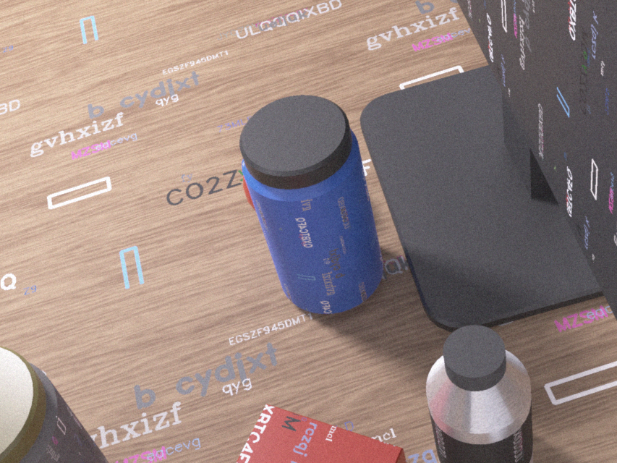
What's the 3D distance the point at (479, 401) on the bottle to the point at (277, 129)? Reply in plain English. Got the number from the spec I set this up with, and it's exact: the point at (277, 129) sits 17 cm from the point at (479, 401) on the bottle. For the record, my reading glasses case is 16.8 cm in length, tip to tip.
Measured in 3D, the distance from the point at (479, 401) on the bottle to the point at (277, 129) is 17 cm.

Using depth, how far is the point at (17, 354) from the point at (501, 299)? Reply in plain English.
A string stretched from the point at (17, 354) to the point at (501, 299) would measure 25.8 cm.

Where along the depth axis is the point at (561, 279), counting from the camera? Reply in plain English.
The distance from the camera to the point at (561, 279) is 56.8 cm.

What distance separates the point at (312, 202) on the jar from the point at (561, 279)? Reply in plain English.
The point at (312, 202) on the jar and the point at (561, 279) are 15.3 cm apart.

